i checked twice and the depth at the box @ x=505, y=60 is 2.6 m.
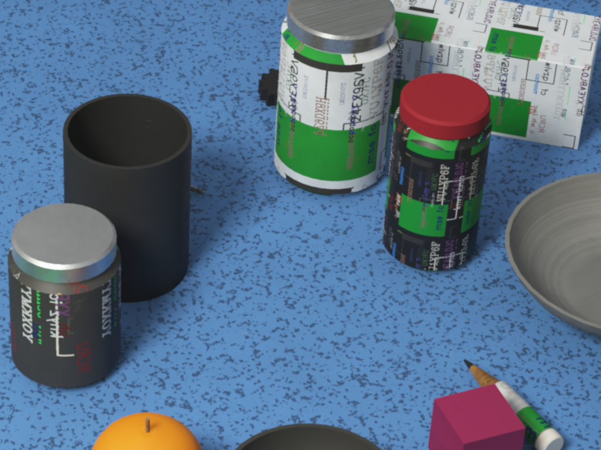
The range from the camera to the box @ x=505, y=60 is 2.6 m.
